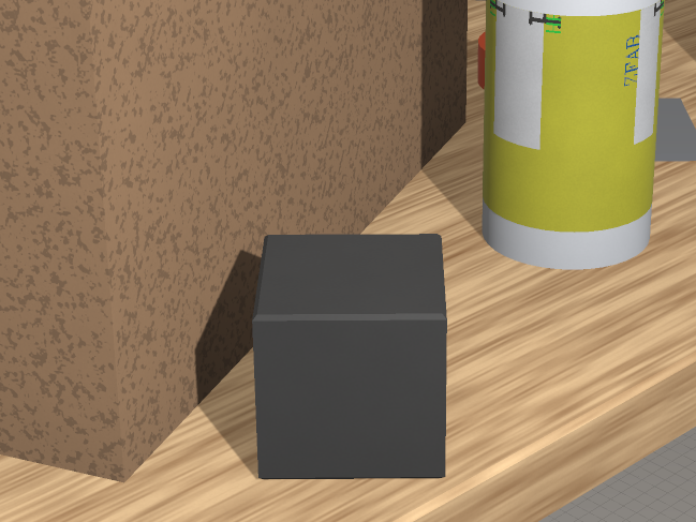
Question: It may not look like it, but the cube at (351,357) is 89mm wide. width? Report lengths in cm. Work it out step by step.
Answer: Actual size = 8.9 cm (from the question)
No estimate is needed, so the answer is 8.9 cm.
